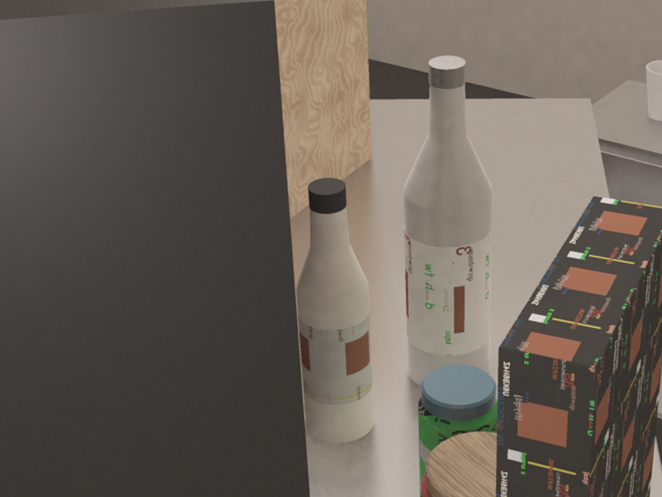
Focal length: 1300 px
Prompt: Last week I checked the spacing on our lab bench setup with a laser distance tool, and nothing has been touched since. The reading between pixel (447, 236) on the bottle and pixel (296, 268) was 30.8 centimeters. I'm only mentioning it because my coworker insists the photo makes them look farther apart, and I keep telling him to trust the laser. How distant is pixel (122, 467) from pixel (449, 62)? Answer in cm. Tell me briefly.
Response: 44.6 centimeters

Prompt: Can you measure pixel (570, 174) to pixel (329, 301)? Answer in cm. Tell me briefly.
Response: Straight line: 56.7 centimeters.

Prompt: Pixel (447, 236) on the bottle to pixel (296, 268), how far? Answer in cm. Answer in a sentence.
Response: It comes to 30.8 centimeters.

